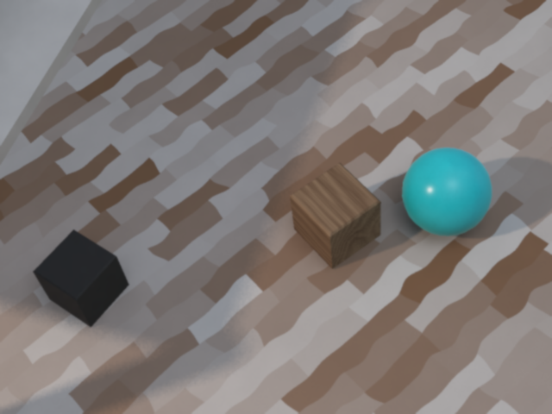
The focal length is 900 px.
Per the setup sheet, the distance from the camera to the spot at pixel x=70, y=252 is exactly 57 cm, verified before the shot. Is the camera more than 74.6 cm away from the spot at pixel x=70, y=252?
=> no
